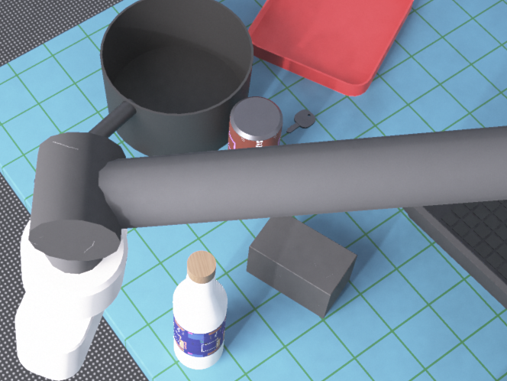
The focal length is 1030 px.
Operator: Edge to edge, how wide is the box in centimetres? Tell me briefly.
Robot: The true width of the box is 12 centimetres.
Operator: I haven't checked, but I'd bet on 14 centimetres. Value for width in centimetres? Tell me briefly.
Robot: The true width of the box is 12 centimetres.
